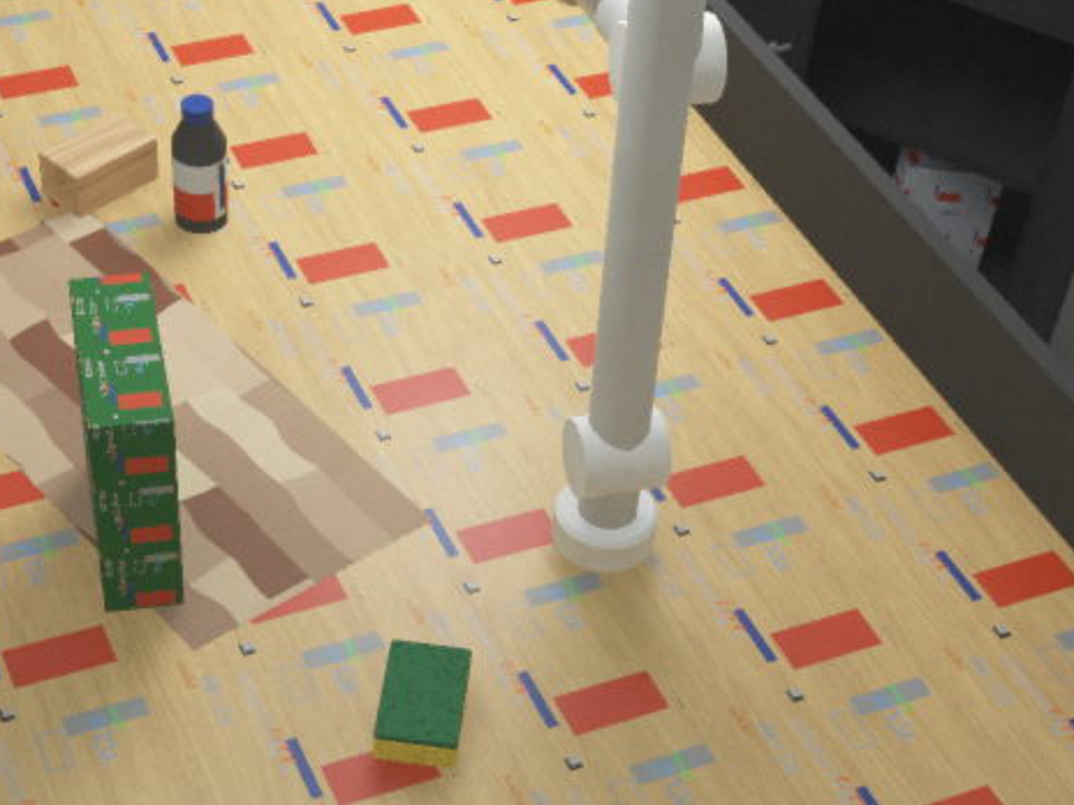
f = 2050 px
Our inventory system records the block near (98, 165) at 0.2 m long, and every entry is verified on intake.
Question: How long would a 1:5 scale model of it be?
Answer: 0.04 m

